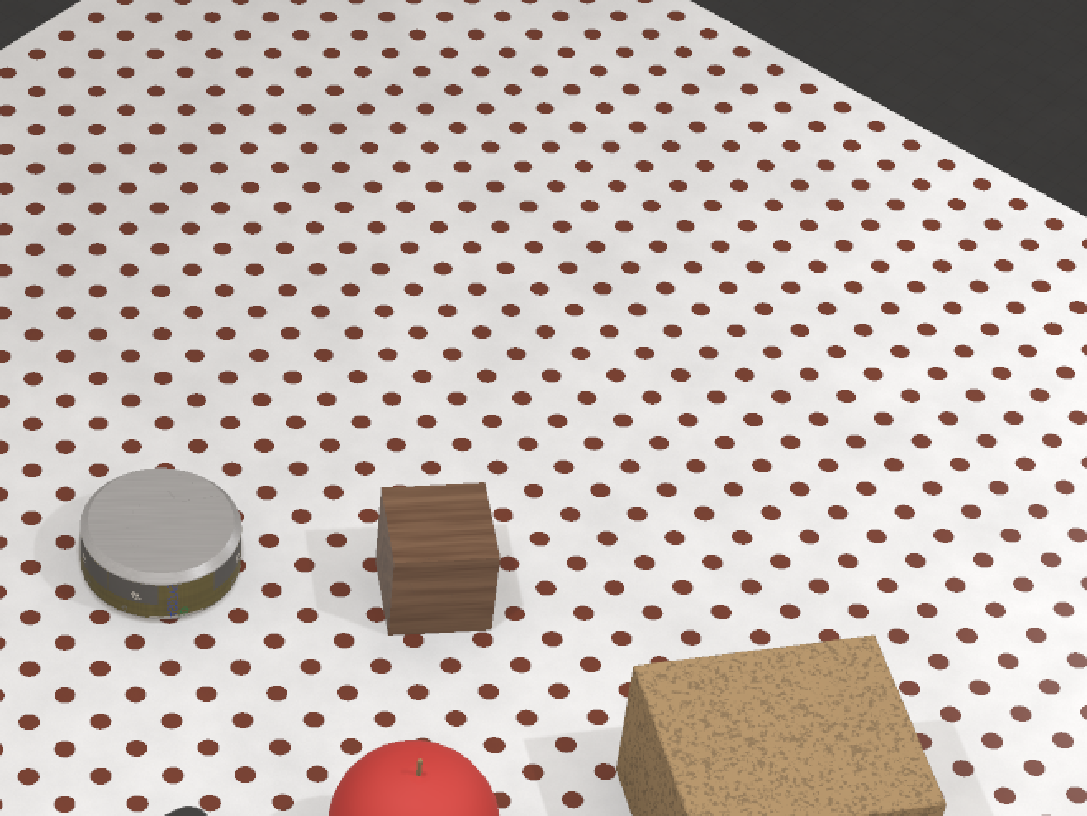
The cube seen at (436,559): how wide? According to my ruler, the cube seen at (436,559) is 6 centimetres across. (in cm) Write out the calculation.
Actual span = 6.0 cm (given)
So the width is 6.0 cm.
